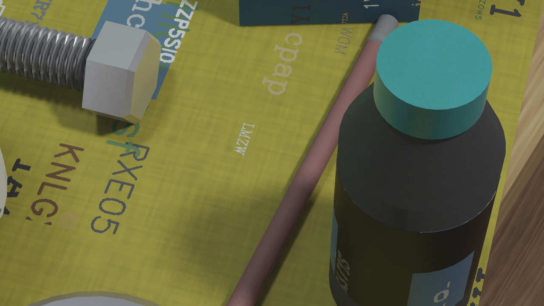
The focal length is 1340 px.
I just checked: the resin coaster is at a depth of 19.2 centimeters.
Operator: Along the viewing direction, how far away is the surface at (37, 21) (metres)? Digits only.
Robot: 0.502
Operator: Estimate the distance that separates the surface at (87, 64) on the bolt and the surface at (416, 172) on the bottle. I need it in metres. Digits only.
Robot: 0.144
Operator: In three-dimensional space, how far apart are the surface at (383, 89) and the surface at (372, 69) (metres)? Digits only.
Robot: 0.137
